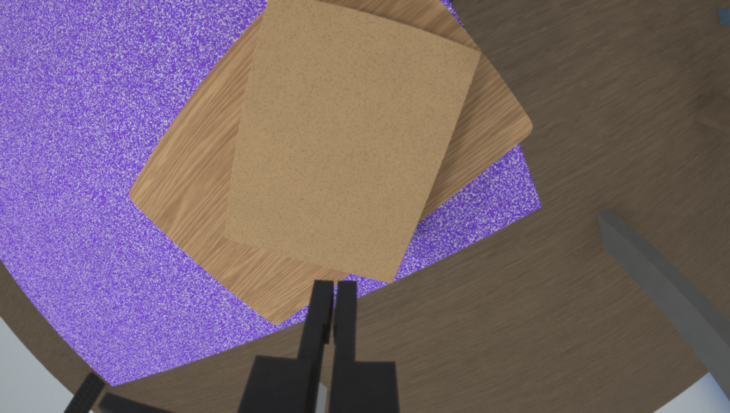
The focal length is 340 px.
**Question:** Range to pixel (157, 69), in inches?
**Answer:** 11.9in

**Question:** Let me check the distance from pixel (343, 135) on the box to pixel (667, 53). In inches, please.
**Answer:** 68.1in

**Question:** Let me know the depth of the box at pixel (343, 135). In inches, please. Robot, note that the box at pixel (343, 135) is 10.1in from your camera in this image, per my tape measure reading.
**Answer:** 10.1in

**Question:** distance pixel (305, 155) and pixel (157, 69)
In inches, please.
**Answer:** 8.2in

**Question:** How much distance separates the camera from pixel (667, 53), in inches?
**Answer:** 38.6in

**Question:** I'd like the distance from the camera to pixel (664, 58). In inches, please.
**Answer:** 39.1in

